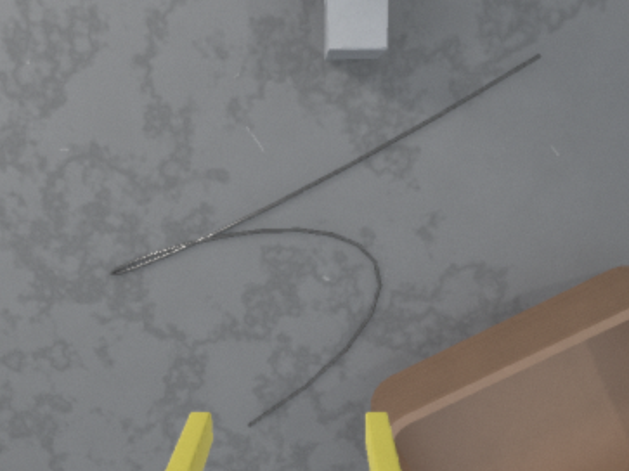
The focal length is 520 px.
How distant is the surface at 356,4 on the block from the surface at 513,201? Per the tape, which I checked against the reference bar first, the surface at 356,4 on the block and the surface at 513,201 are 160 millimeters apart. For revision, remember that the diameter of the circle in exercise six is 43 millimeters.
160 millimeters.
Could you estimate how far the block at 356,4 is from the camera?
280 millimeters.
